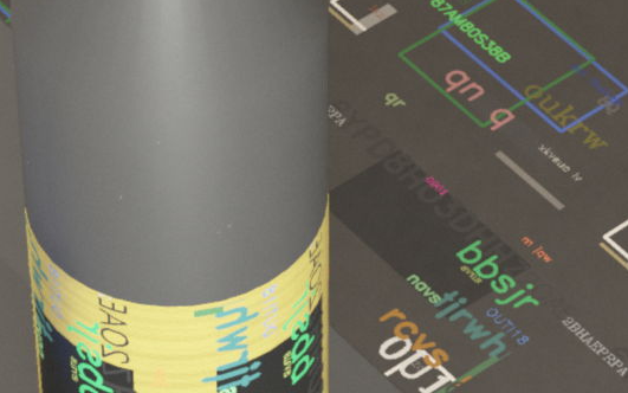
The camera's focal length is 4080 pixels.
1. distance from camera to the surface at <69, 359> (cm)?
Roughly 119 cm
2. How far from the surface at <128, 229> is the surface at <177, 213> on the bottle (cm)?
Roughly 1.6 cm
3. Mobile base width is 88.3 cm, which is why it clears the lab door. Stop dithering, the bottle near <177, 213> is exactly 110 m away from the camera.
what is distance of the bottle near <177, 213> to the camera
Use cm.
That 110 m doesn't fit this picture. I'd estimate 112.4 cm.
